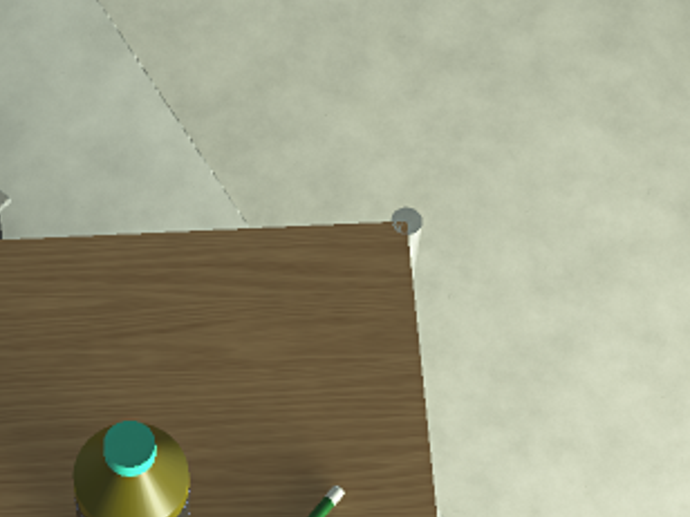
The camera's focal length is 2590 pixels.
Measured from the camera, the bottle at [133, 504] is 1.5 m away.
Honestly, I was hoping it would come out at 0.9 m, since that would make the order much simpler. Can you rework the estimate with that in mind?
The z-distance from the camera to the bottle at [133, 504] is 1.5 m.
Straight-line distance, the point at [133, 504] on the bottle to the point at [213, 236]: 0.3 m.
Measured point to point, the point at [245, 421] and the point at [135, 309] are 0.1 m apart.
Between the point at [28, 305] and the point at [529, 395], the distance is 1.8 m.
